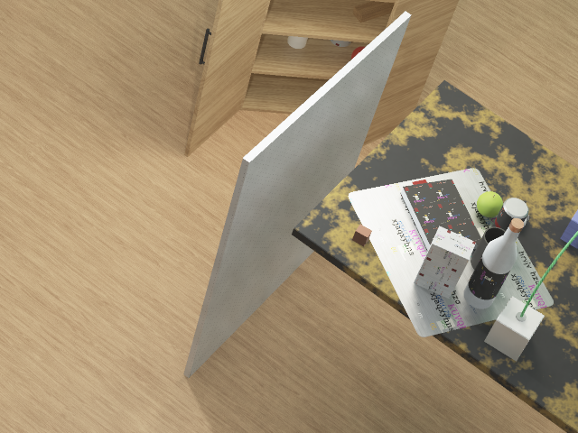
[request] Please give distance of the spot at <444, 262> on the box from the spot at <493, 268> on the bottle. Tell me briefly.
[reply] About 12 centimetres apart.
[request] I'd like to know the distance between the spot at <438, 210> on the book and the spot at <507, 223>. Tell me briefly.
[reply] Roughly 18 centimetres in a straight line.
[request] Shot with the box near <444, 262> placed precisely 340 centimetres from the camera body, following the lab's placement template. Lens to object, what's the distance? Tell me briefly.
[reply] From what you told me, 340 centimetres.
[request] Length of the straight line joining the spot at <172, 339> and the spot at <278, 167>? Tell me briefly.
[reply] Straight line: 86 centimetres.
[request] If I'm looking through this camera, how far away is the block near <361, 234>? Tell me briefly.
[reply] Depth: 351 centimetres.
